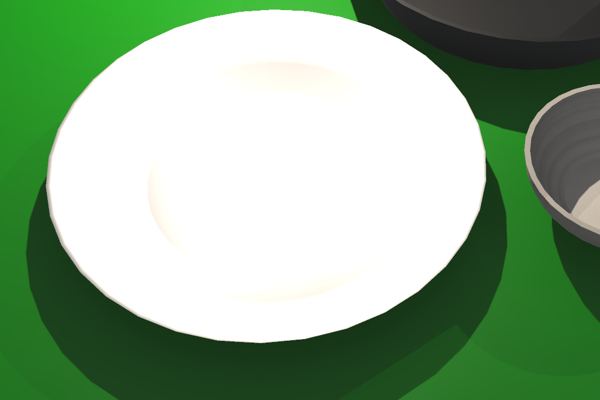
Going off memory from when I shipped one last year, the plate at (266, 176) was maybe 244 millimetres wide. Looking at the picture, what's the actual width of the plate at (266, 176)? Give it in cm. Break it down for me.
Depth ≈ 55.6 cm
Edges: (47, 196), (485, 155)
Span in the image = √((485 - 47)² + (196 - 155)²) = 440 px
Focal length ≈ 1060 px
Actual span = depth × span in the image / focal length = 55.6 × 440 / 1060 = 23.1 cm
